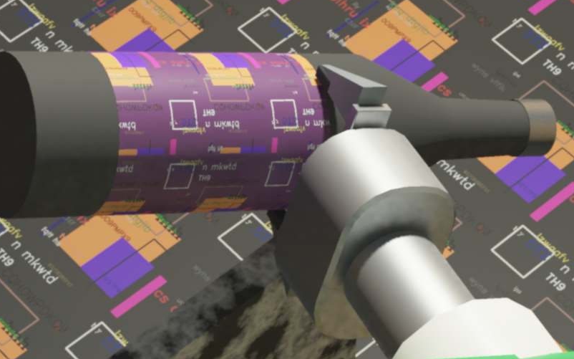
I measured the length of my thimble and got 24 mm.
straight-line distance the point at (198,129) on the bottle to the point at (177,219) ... 1076 mm
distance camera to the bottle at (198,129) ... 1017 mm
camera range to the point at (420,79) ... 2187 mm
